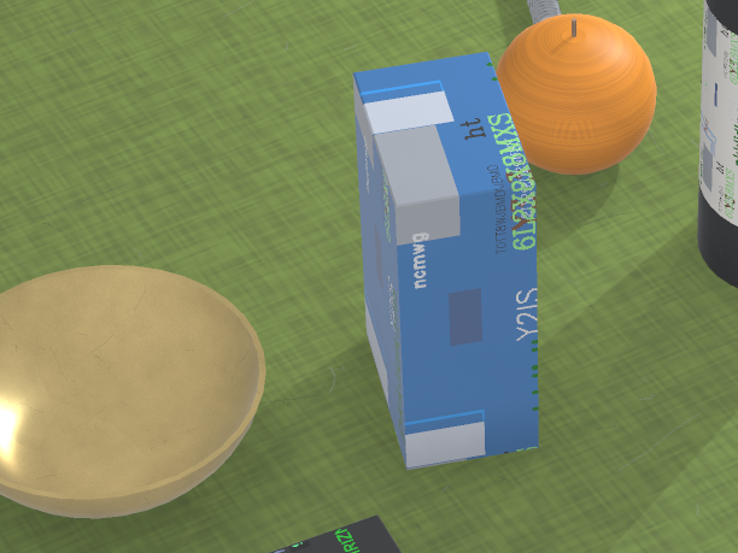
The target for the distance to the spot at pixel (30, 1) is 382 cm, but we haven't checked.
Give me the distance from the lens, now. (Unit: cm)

Approximately 198 cm

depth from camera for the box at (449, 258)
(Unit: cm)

Approximately 163 cm

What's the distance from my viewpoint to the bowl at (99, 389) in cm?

Approximately 175 cm

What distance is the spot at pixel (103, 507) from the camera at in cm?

Approximately 165 cm

